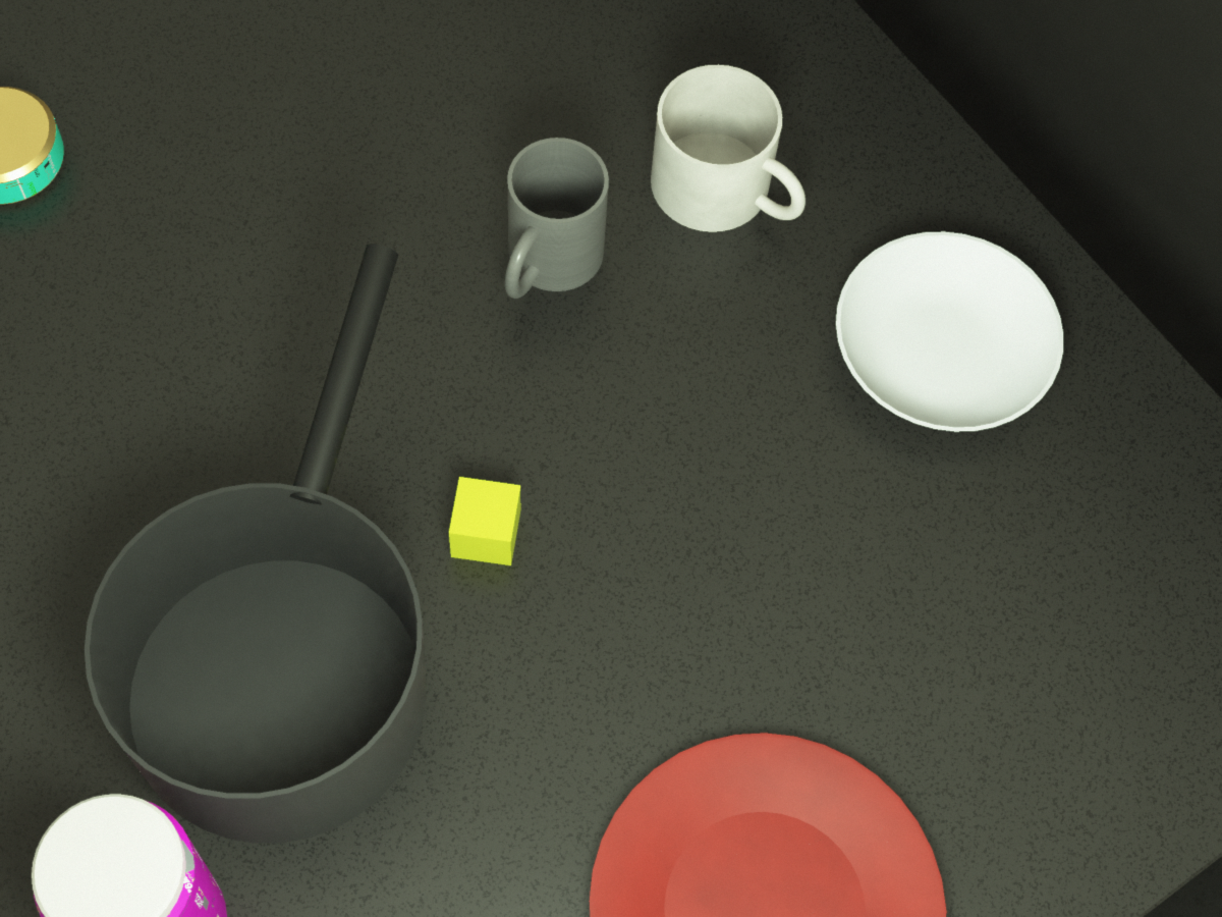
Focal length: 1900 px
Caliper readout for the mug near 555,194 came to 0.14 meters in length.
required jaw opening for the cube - 0.06 meters.
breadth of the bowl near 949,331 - 0.2 meters.
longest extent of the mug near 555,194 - 0.14 meters.
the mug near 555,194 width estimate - 0.08 meters.
